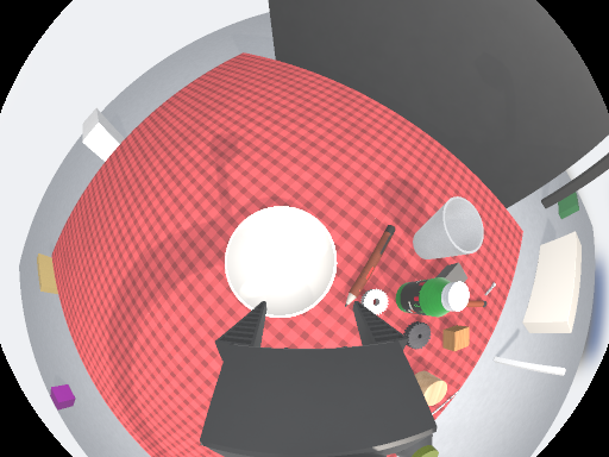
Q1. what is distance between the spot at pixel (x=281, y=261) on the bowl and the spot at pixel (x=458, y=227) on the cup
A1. about 26.1 centimetres

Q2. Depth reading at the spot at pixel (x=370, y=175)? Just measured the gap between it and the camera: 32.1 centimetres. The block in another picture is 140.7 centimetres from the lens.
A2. 32.1 centimetres

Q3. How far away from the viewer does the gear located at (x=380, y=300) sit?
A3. about 24.6 centimetres

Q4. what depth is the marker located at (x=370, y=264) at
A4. about 26.2 centimetres

